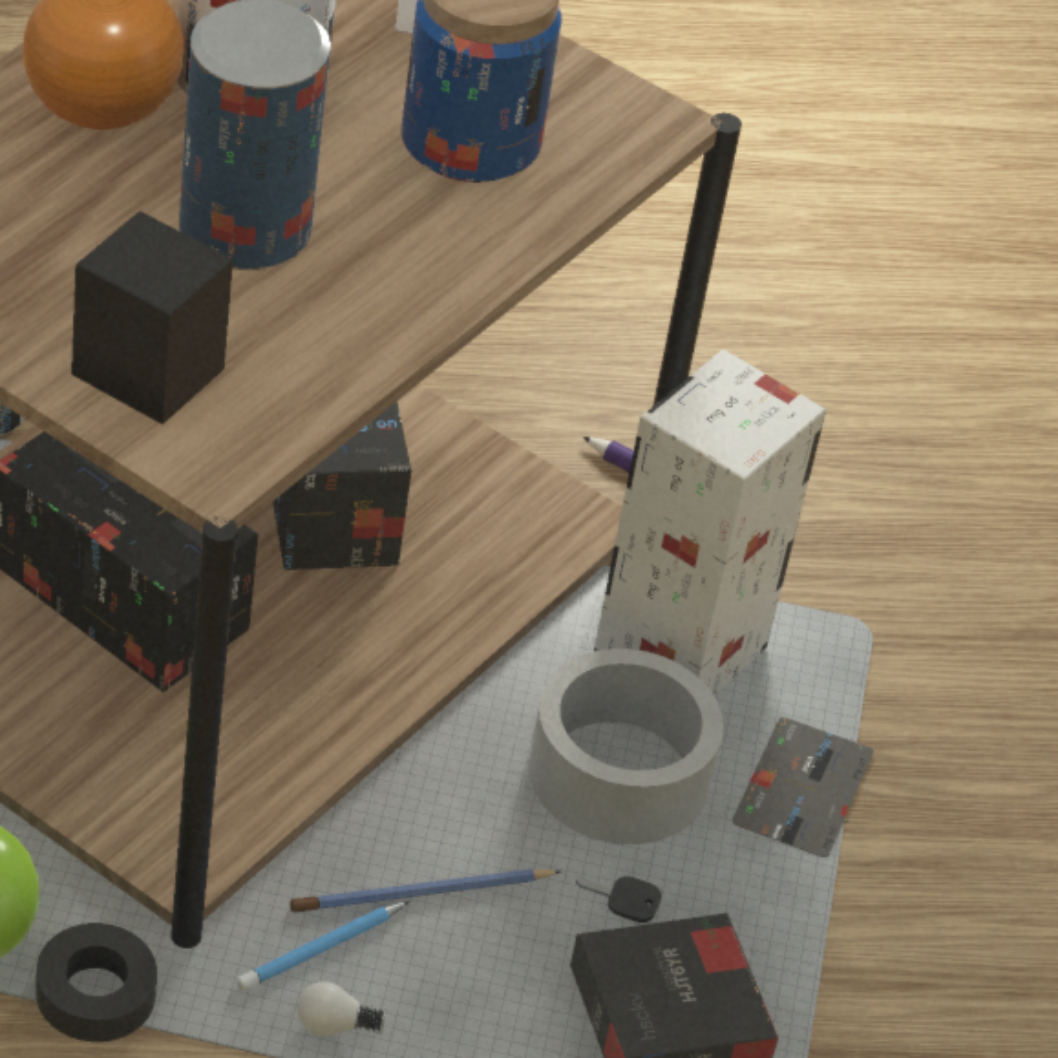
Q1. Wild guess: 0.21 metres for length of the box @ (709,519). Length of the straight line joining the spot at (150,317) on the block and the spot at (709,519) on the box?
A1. 0.39 metres

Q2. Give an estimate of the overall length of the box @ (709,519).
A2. 0.17 metres

